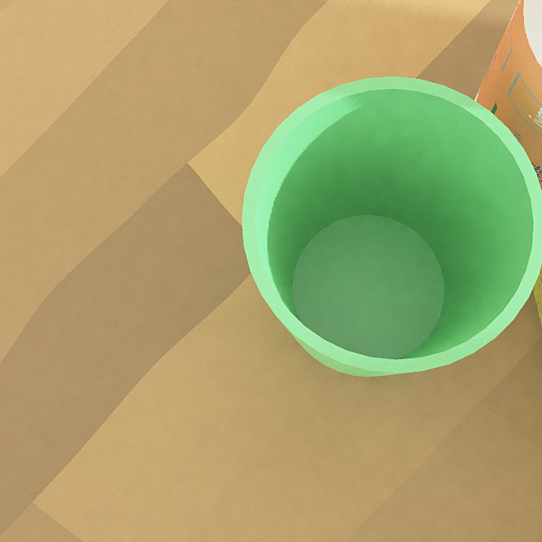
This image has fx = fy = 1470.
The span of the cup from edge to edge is 0.068 meters.
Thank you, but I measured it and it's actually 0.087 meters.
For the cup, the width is 0.087 meters.
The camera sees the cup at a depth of 0.525 meters.
